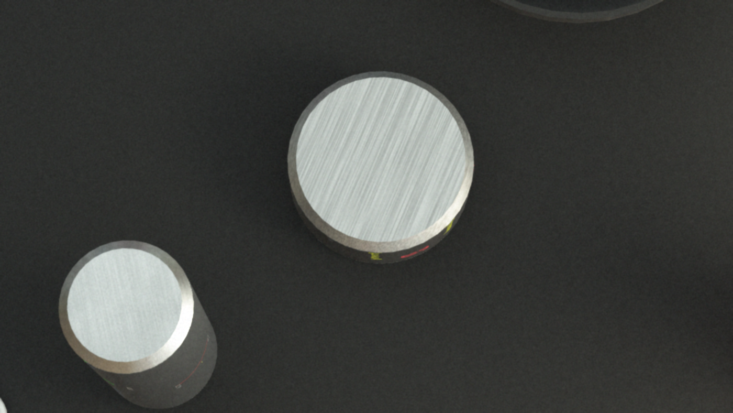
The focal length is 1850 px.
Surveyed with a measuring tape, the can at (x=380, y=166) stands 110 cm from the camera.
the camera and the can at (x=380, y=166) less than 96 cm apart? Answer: No.
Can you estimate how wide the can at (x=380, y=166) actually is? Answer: Approx. 11 cm.
